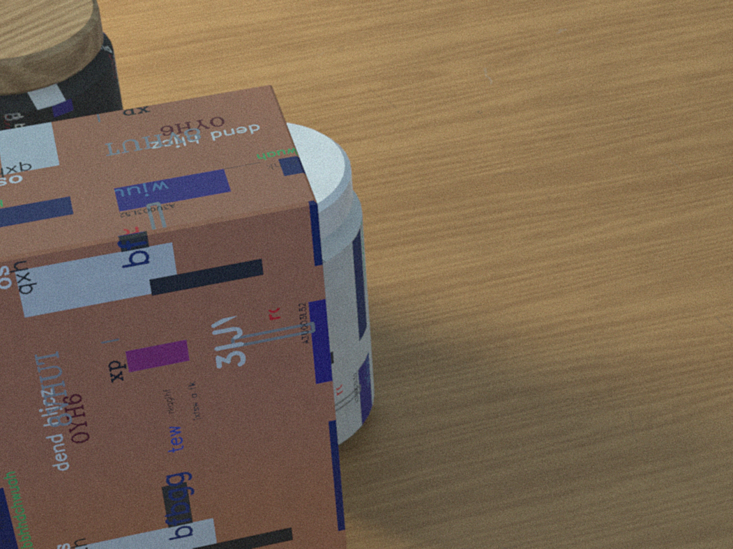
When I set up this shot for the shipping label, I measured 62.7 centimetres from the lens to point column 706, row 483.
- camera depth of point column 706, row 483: 62.7 centimetres
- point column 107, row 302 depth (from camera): 45 centimetres
